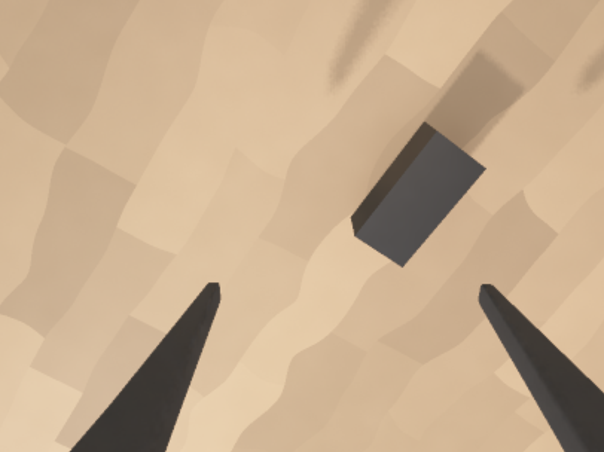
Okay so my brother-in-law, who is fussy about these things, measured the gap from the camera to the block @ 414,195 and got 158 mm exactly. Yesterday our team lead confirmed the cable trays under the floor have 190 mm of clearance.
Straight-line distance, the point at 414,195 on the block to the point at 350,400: 110 mm.
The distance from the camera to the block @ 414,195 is 158 mm.
